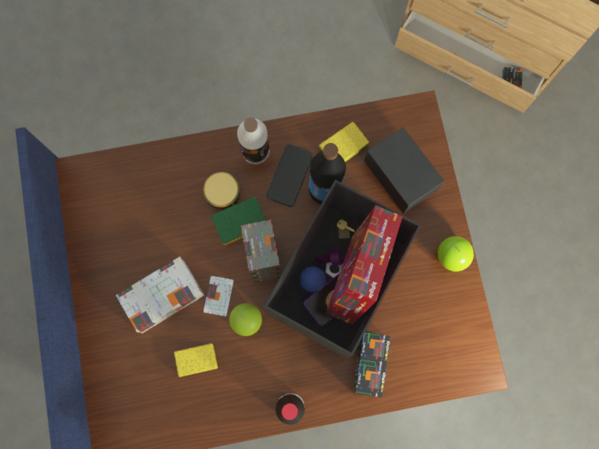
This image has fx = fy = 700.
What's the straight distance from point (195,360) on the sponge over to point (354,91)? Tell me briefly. My estimate is 1.47 metres.
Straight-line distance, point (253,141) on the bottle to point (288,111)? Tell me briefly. ~1.16 metres
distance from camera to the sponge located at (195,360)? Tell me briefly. Looks like 1.55 metres.
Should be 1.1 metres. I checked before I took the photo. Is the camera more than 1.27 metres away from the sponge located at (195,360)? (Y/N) N.
